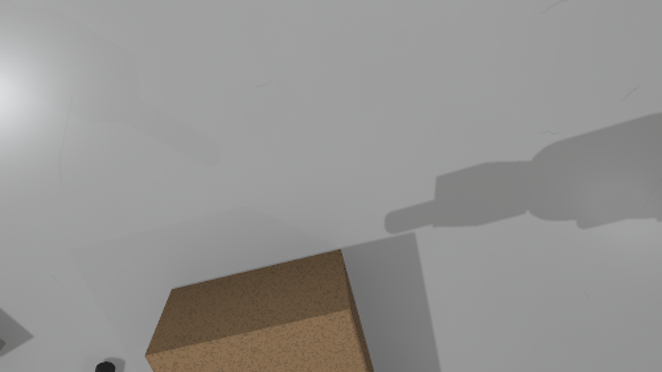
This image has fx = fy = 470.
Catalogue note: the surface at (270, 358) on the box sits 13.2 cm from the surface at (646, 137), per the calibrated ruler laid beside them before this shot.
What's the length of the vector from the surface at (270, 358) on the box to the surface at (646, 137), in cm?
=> 13.2 cm
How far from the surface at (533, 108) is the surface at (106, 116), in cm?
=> 12.5 cm
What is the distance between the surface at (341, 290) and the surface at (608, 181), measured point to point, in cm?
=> 9.3 cm
